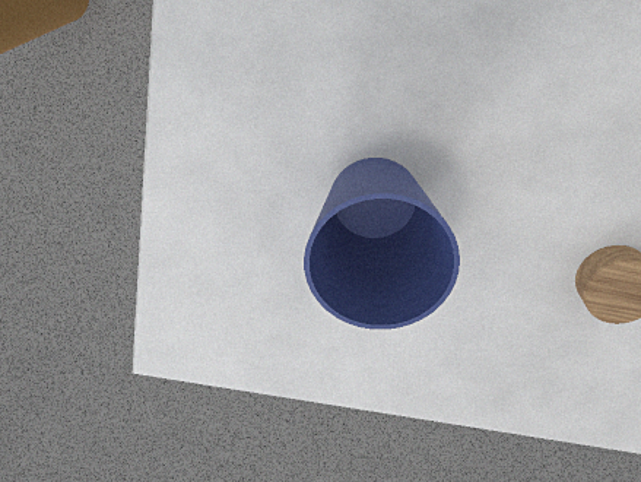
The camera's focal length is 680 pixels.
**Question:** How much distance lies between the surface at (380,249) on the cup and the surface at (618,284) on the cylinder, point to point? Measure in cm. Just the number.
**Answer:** 15.6

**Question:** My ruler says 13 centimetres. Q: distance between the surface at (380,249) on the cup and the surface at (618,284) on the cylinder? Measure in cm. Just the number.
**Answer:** 13

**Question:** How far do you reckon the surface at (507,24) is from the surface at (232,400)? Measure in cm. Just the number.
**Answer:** 99.7

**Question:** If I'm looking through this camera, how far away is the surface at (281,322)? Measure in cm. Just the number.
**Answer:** 41.8

